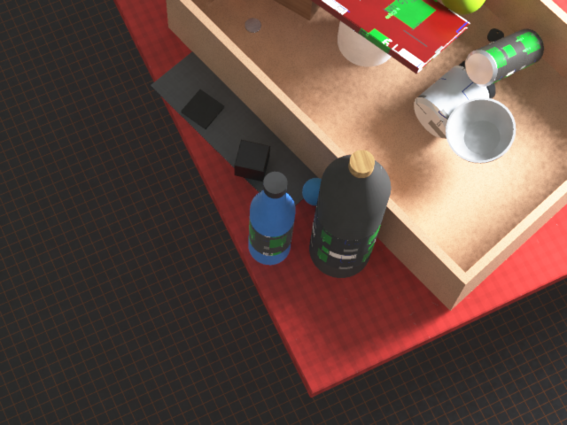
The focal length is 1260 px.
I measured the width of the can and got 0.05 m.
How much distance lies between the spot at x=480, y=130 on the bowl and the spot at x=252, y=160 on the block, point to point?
0.32 m
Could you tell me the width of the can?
0.05 m
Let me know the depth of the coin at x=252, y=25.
Depth: 1.85 m.
